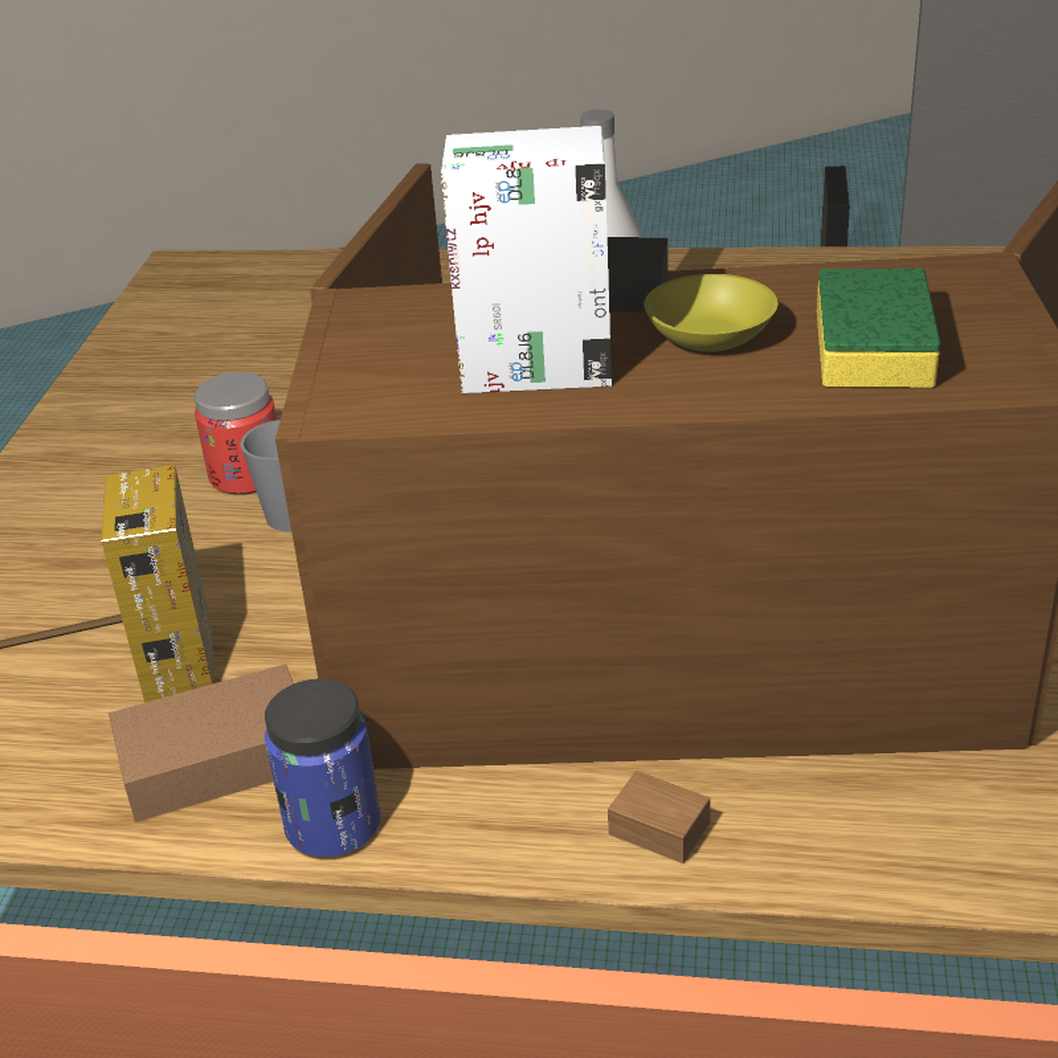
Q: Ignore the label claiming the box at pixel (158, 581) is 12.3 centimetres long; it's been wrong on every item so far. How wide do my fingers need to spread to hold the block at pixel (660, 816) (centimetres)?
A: about 6.3 cm
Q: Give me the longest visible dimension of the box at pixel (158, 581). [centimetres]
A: about 17.7 cm
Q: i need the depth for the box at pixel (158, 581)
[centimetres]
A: about 113.6 cm
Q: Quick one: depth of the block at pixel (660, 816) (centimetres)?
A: about 102.9 cm
